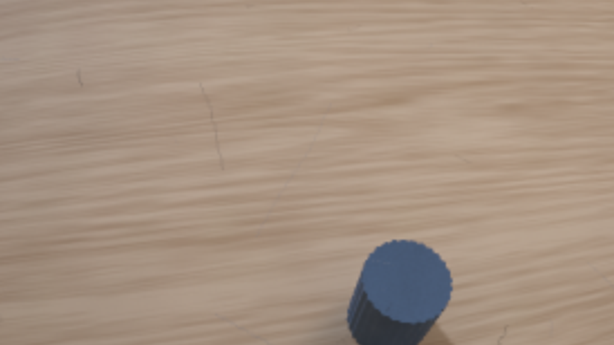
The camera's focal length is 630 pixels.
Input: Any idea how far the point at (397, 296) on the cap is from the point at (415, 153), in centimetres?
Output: 6
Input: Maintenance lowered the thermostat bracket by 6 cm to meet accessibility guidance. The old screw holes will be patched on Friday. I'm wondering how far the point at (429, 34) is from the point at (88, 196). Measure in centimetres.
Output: 13
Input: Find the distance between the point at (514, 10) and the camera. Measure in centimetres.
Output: 23
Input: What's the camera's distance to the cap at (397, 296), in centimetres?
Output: 13
